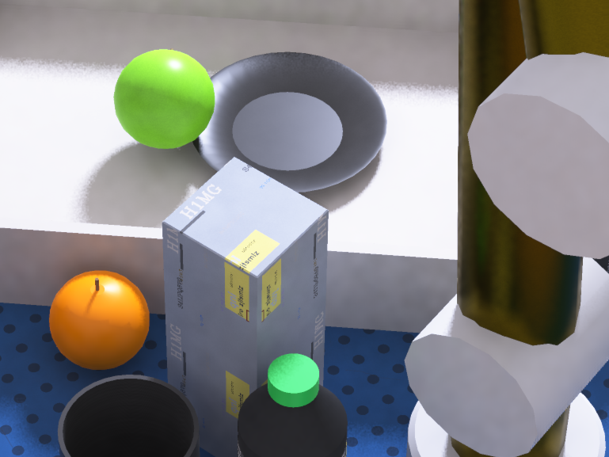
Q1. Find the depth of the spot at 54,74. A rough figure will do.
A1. Approximately 1.9 m.

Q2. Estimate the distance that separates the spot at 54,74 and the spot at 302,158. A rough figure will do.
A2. Approximately 0.2 m.

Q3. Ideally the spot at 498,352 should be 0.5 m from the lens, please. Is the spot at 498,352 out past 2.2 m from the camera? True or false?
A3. False.

